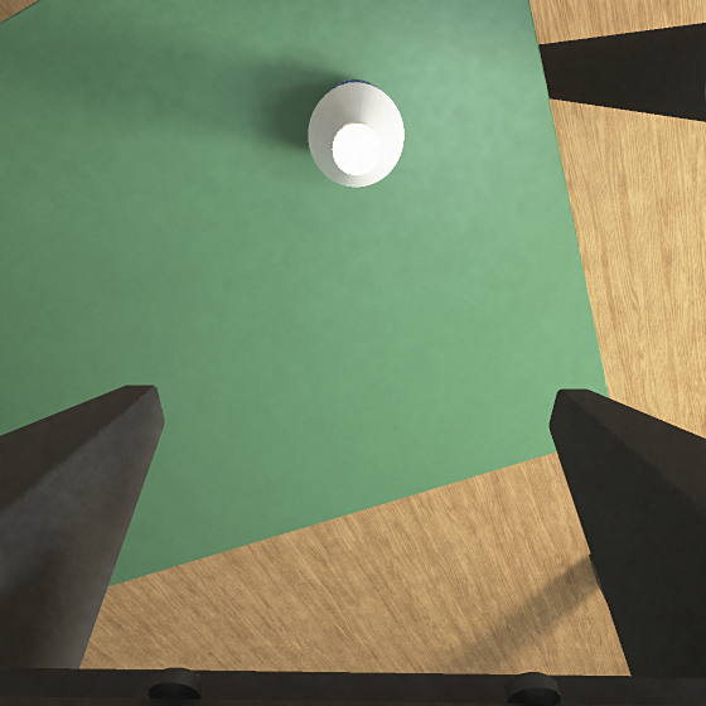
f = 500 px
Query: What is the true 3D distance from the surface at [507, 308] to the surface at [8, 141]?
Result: approx 55.9 centimetres
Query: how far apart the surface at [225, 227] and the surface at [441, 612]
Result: My estimate is 185 centimetres.
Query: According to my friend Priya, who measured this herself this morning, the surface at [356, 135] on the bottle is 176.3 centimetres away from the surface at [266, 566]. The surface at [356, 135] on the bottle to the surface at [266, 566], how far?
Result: I get 176.3 centimetres.
